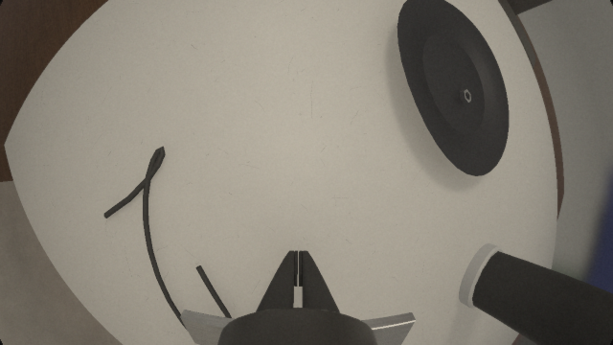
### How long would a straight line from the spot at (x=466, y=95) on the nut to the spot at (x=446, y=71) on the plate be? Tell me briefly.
I get 1.4 inches.

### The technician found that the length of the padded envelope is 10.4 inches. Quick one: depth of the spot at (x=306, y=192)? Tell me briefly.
Maybe 5.6 inches.

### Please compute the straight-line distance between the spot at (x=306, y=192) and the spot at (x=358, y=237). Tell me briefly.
The distance is about 2.1 inches.

